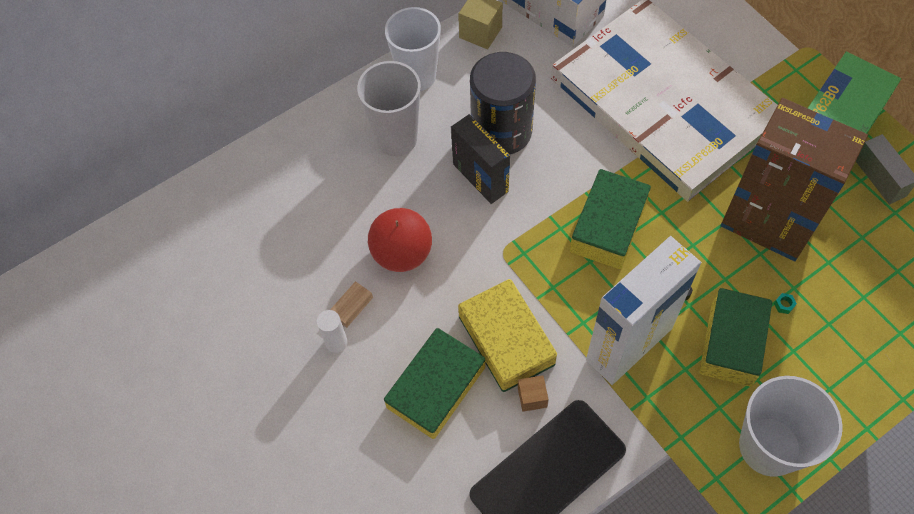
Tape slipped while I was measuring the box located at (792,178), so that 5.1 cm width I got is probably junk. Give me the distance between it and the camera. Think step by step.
Physical span: about 9.0 cm
Edges: (750, 158), (833, 199)
Span in the image = sqrt((833 - 750)^2 + (199 - 158)^2) = 93 px
Focal length: about 990 px
Distance from the camera = focal length * physical span / span in the image = 990 * 9.0 / 93 = 95.8 cm
